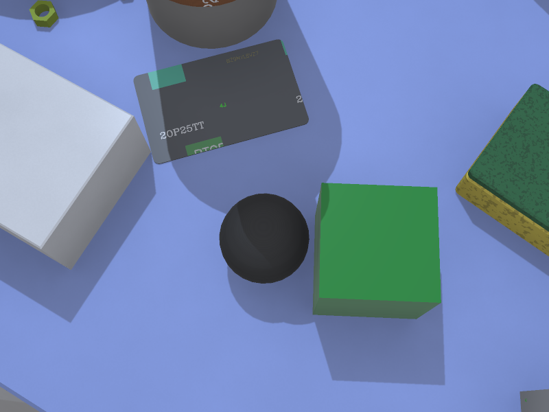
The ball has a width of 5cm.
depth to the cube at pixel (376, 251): 34cm
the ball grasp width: 5cm
